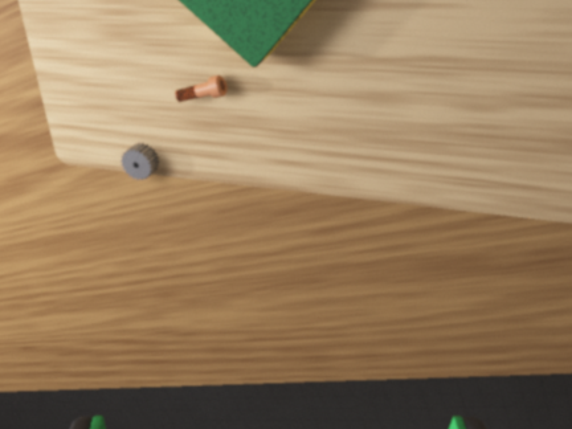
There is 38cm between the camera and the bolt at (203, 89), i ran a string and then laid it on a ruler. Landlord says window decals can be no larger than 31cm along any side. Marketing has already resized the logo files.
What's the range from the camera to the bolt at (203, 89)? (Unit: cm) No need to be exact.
38cm
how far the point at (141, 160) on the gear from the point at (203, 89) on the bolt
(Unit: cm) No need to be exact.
9cm
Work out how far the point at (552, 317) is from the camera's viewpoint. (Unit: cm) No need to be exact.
42cm
